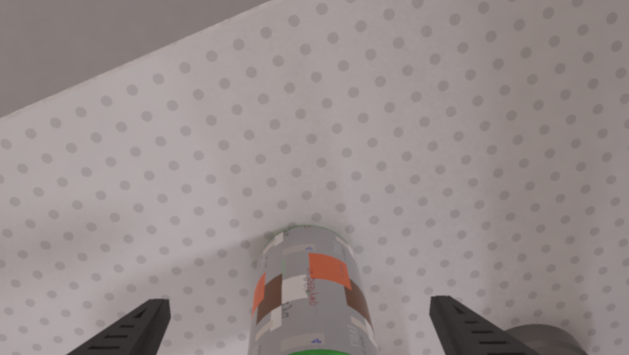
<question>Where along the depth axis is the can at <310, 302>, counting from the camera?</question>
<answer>9.4 inches</answer>
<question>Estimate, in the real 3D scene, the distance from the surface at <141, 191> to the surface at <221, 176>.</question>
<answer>2 inches</answer>
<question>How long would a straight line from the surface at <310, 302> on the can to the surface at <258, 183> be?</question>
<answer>3.7 inches</answer>
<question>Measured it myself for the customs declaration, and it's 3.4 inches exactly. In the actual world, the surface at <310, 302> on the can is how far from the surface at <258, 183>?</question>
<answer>3.4 inches</answer>
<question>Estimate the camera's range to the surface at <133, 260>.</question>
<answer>11.7 inches</answer>
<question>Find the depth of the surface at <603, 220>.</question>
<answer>11.9 inches</answer>
